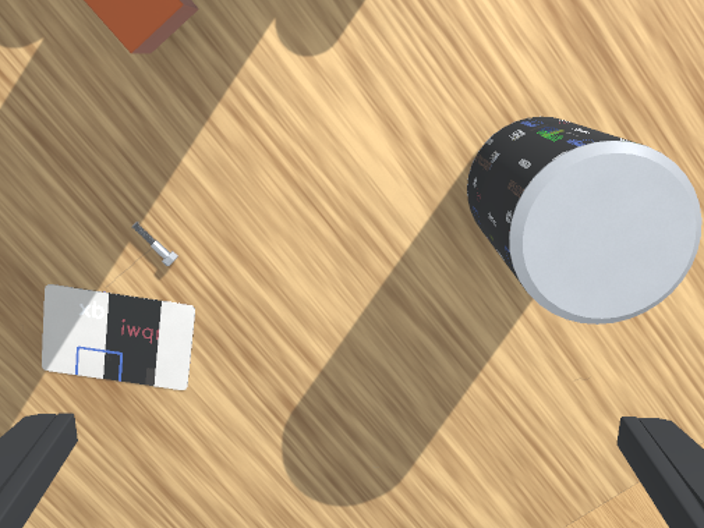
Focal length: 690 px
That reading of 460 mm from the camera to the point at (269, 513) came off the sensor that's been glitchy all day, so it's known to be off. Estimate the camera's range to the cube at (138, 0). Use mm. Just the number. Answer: 309
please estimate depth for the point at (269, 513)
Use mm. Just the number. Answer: 431
